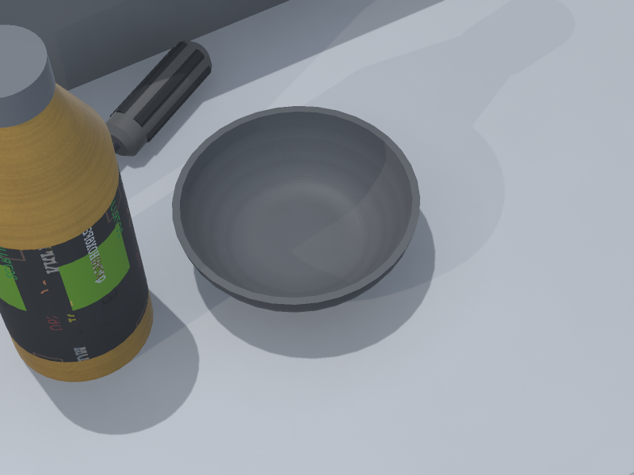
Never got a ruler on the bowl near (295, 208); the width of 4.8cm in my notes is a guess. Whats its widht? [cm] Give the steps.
Distance from the camera ≈ 50.6 cm
Edge pixels: (172, 209), (418, 209)
Size in the image = 418 - 172 = 246 px
Focal length ≈ 1330 px
Real size = distance from the camera × size in the image / focal length = 50.6 × 246 / 1330 = 9.4 cm
